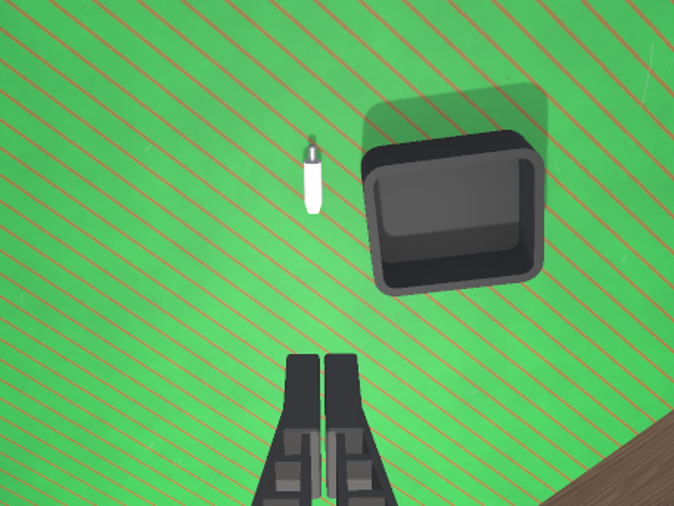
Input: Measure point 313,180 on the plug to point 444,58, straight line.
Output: approx. 4.5 in
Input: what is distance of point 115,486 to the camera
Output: approx. 22.5 in
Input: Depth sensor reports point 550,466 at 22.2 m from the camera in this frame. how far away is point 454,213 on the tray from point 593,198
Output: approx. 3.8 in
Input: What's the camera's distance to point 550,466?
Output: Roughly 22.2 in. The 22.2 m figure must have the wrong number or unit.
